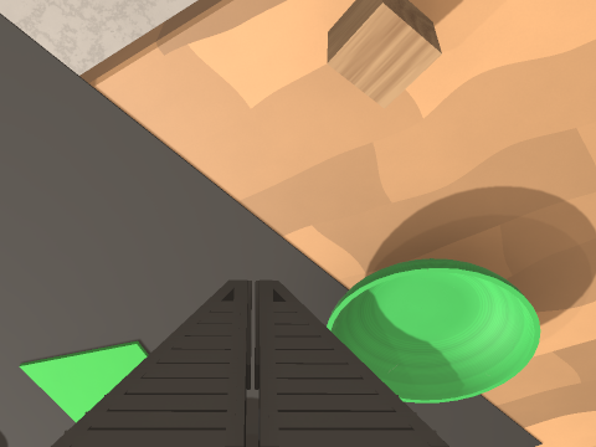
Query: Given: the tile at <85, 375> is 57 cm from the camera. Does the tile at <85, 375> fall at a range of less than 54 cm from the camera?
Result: no
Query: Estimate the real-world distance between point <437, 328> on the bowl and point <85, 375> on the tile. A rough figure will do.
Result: ~33 cm
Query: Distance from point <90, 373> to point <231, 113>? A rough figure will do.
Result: ~32 cm
